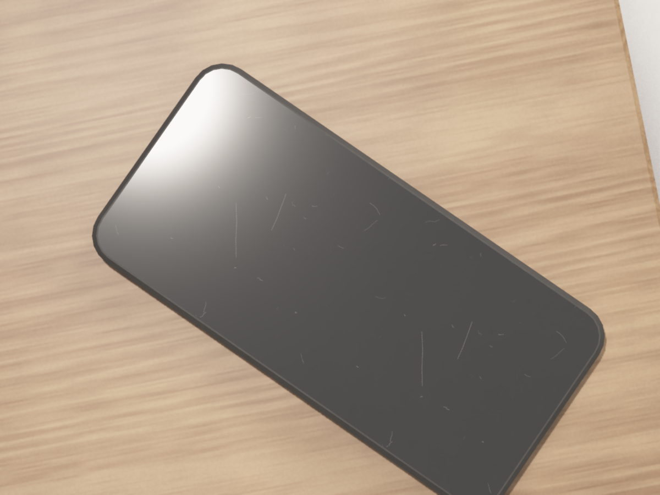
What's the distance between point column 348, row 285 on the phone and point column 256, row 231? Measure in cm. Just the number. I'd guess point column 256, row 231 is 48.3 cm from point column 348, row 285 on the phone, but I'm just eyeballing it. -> 3.3
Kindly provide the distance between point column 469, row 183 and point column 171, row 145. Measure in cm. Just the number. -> 9.3
